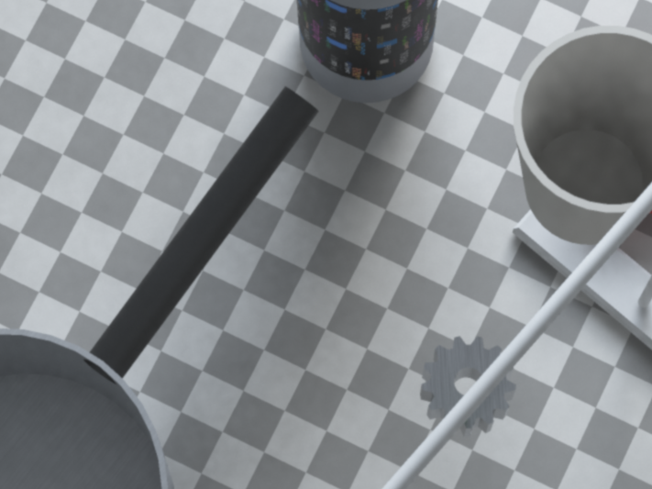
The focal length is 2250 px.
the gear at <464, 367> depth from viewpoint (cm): 79.7
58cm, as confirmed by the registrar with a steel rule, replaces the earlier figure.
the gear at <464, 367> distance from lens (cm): 58
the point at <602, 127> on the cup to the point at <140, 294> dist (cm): 22.1
